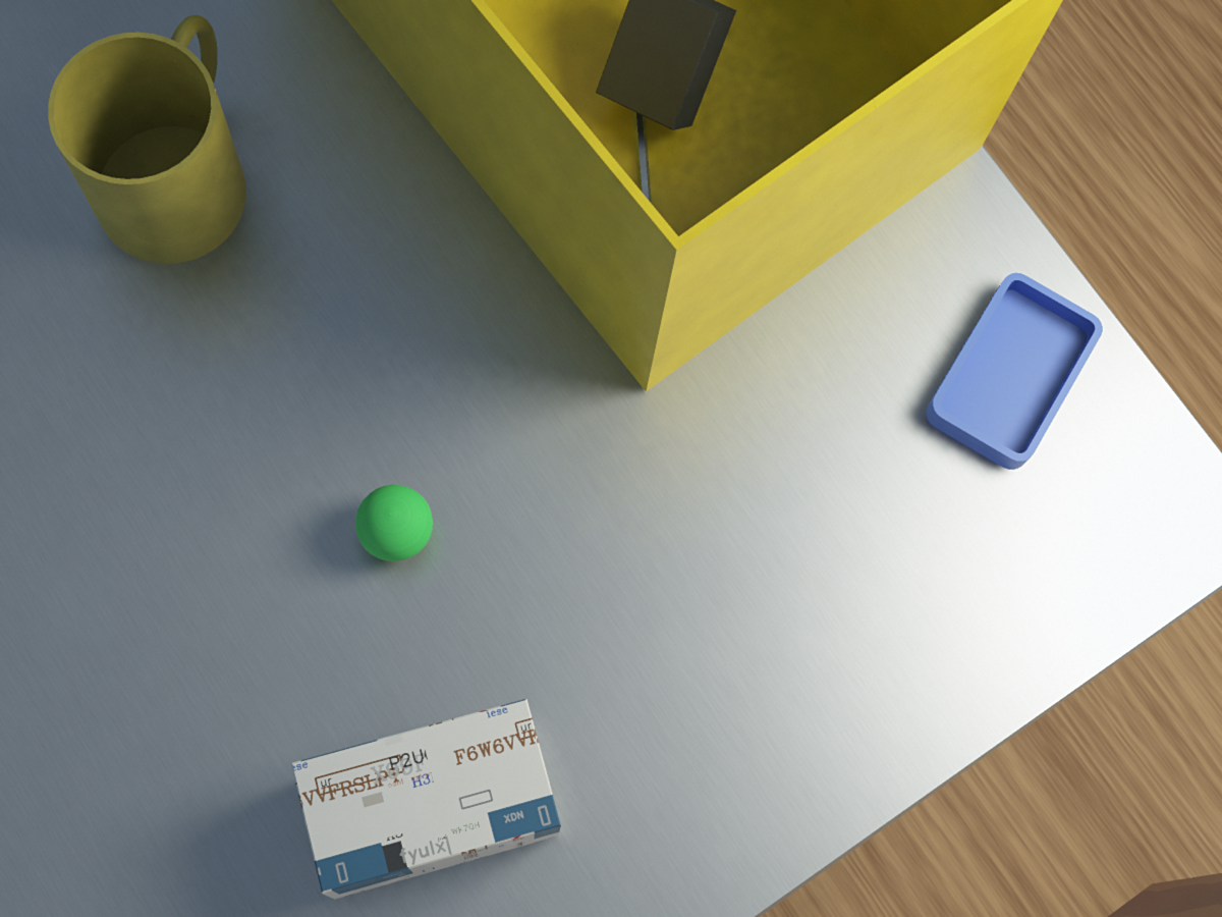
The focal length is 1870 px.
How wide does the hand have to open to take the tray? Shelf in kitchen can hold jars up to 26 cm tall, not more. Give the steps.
Depth ~ 108.8 cm
Edge pixels: (965, 342), (1064, 400)
Apparent size = sqrt((1064 - 965)**2 + (400 - 342)**2) = 115 px
True size = depth * apparent size / focal length = 108.8 * 115 / 1870 = 6.7 cm
